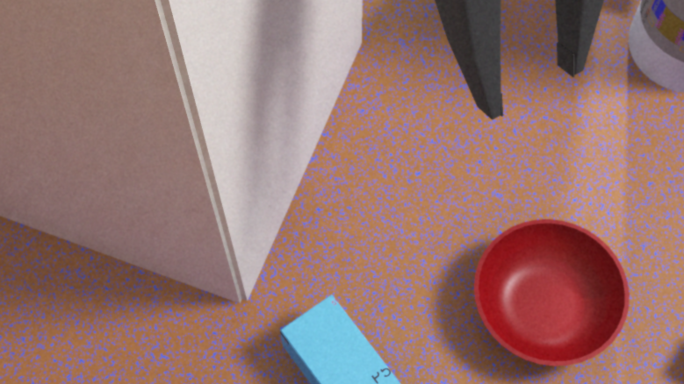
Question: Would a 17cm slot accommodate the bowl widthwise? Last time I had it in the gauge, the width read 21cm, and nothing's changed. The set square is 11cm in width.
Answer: No.

